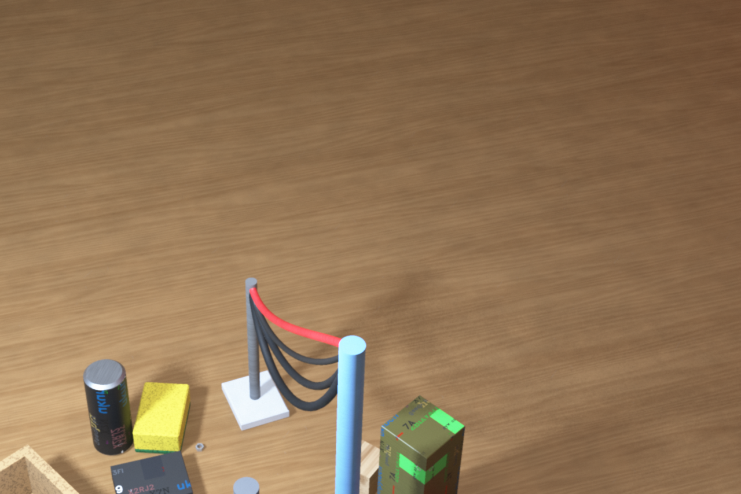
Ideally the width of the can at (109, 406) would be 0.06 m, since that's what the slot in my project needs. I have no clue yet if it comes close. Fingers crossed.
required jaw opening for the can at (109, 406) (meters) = 0.05
